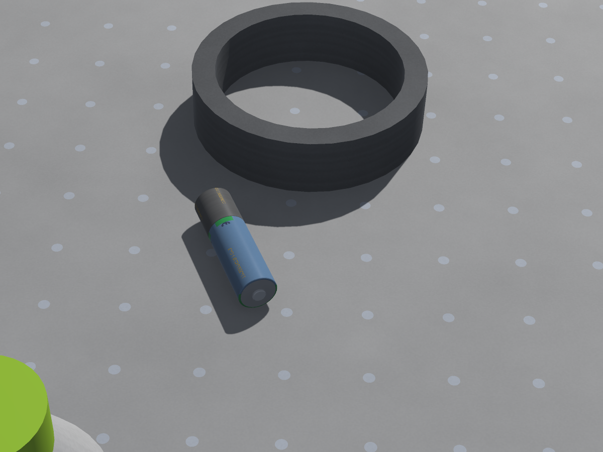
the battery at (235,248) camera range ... 17.3 inches
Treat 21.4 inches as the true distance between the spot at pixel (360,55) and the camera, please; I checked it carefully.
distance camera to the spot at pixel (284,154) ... 18.9 inches
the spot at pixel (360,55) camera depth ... 21.4 inches
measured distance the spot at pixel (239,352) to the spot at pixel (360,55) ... 6.7 inches
